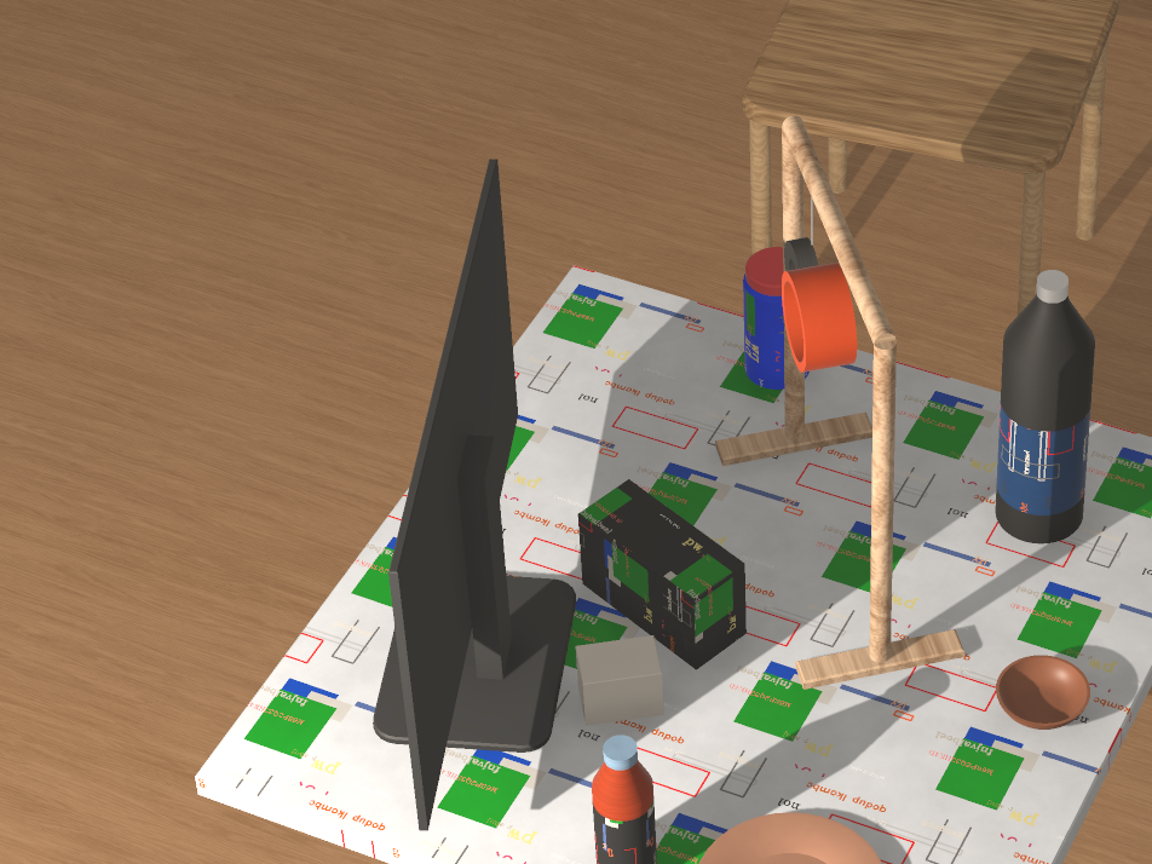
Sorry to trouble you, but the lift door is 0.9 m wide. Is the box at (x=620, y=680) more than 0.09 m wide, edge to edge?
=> No.
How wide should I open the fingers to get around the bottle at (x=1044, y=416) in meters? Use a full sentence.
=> The bottle at (x=1044, y=416) measures 0.08 m across.
